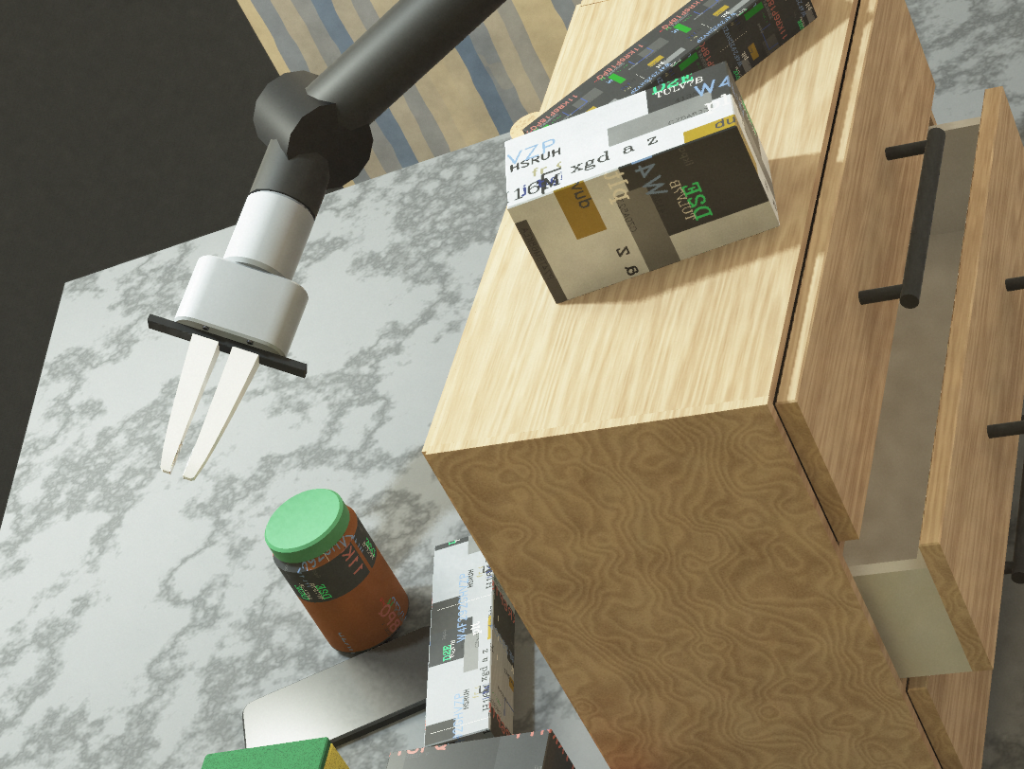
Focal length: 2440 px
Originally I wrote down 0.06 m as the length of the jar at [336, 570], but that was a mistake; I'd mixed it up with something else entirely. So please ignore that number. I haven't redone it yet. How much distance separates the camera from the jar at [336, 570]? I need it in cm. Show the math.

Physical size ≈ 12.7 cm
Edge pixels: (289, 499), (384, 642)
Size in pixels = √((384 - 289)² + (642 - 499)²) = 172 px
Distance from the camera = focal length · physical size / size in pixels = 2440 · 12.7 / 172 = 180.2 cm
